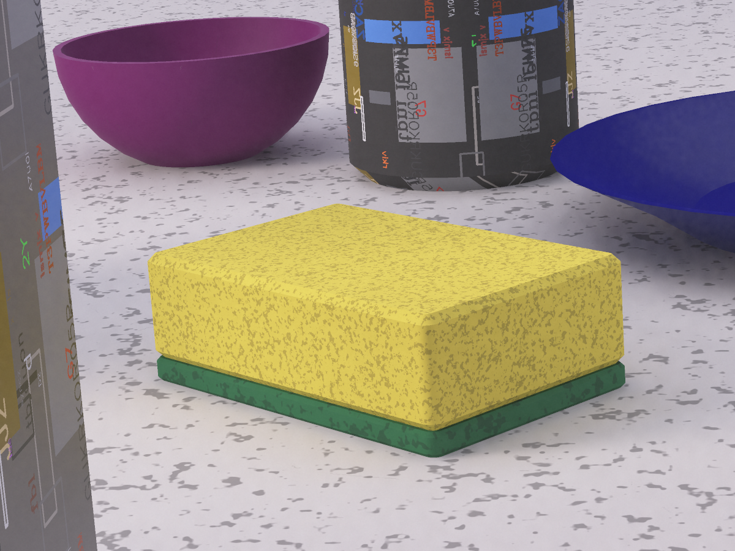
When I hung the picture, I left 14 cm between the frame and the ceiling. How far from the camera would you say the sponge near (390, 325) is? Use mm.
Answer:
502 millimetres
